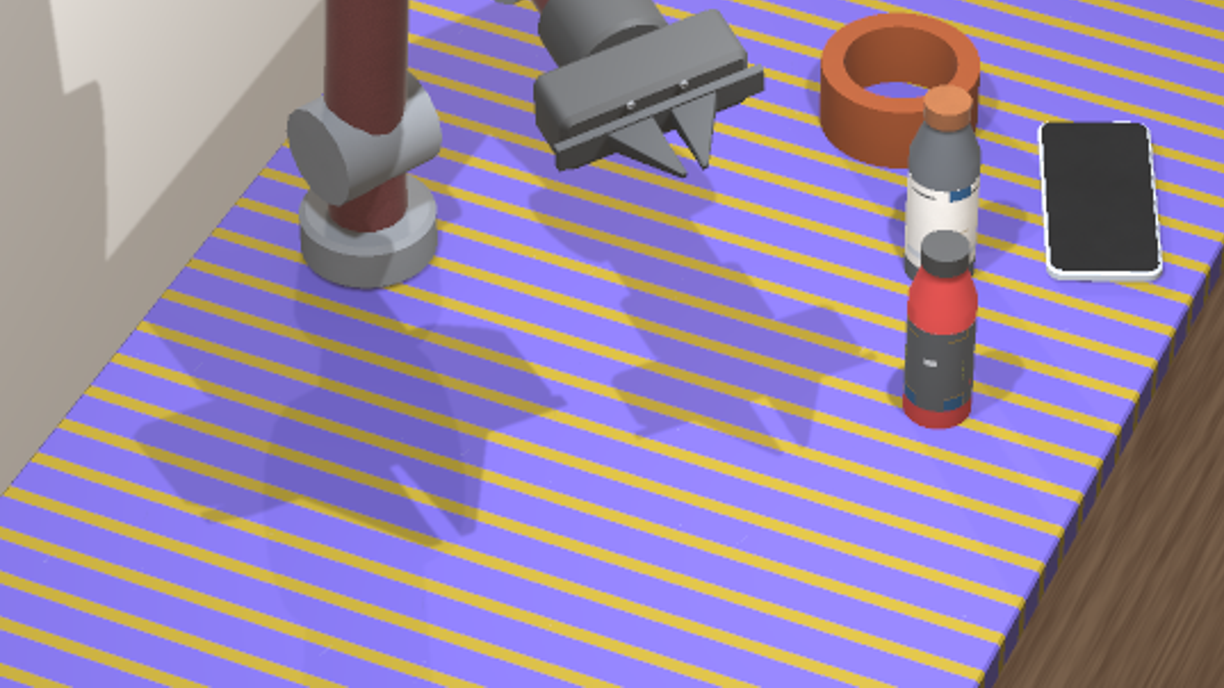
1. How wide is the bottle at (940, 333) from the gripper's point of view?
Just about 4 cm.
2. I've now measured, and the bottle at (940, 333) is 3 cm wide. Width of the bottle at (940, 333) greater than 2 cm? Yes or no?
Yes.
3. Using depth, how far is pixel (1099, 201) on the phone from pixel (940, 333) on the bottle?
19 cm
